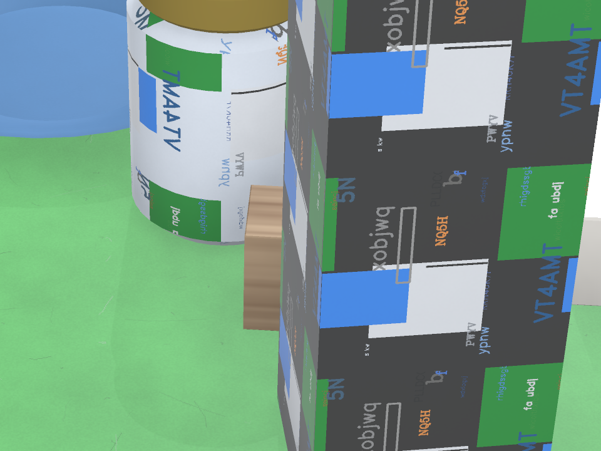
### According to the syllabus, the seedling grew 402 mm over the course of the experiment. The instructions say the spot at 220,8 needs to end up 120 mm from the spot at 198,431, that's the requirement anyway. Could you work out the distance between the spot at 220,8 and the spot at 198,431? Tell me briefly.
approx 135 mm

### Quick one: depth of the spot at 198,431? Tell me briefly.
595 mm.

